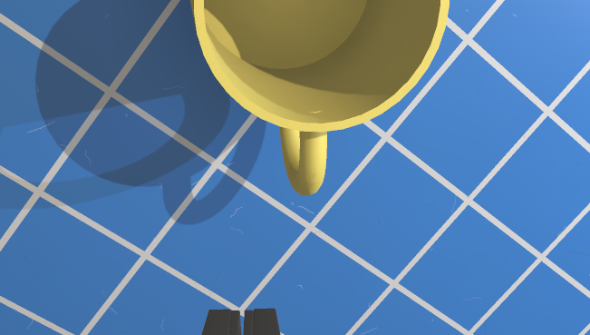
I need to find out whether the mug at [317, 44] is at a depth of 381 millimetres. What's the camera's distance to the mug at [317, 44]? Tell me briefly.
Looks like 301 millimetres.
